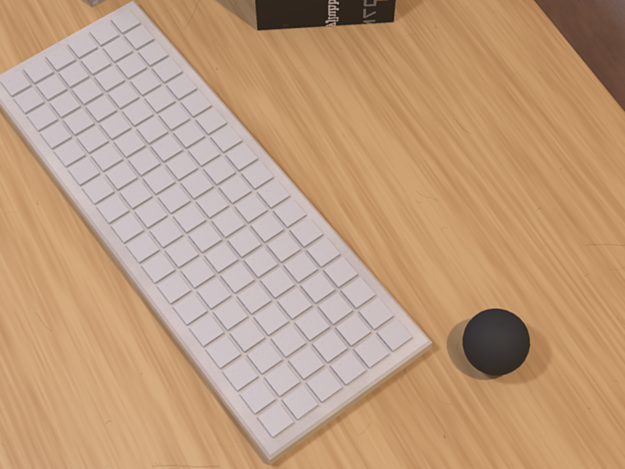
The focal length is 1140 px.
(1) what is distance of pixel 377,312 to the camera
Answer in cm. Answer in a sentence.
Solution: I'd estimate 74.4 cm.
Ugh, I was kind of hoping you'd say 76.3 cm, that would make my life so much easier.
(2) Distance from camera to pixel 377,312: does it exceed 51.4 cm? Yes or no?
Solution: yes
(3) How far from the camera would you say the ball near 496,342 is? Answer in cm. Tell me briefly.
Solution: About 70.8 cm.
